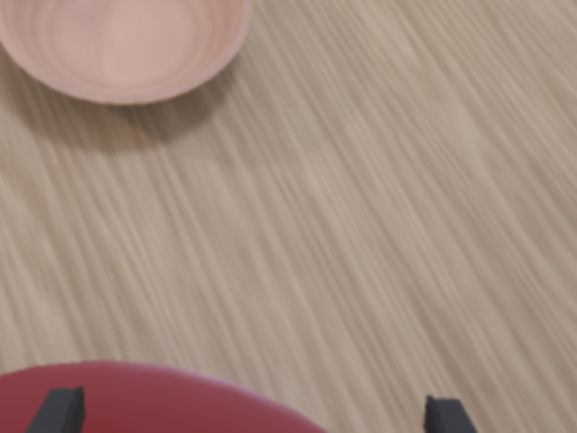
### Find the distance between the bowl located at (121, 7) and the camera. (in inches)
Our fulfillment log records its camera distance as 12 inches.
12 inches

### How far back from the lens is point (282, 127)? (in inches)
11.7 inches

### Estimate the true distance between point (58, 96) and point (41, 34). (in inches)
1 inch

